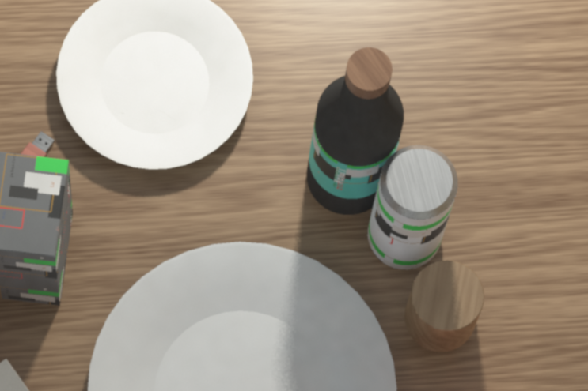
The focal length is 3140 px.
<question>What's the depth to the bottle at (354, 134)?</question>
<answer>2.12 m</answer>
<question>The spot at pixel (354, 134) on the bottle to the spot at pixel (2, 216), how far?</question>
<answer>0.24 m</answer>
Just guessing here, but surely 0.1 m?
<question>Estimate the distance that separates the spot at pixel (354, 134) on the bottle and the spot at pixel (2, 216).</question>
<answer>0.24 m</answer>
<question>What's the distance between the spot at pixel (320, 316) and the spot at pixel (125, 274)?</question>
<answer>0.14 m</answer>
